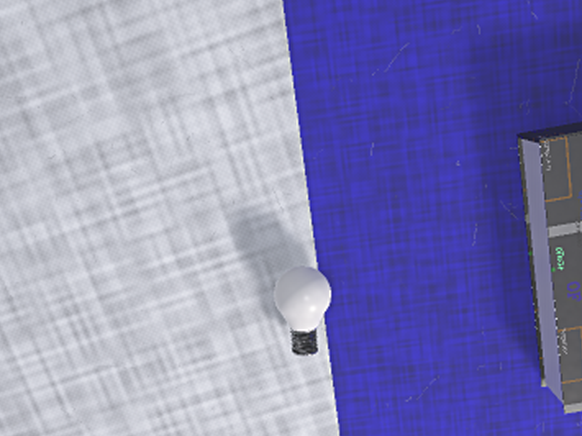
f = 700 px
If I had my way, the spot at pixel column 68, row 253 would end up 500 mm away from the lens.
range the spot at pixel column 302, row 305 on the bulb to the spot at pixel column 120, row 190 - 109 mm
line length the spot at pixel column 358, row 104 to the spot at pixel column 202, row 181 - 86 mm
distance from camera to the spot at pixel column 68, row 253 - 360 mm
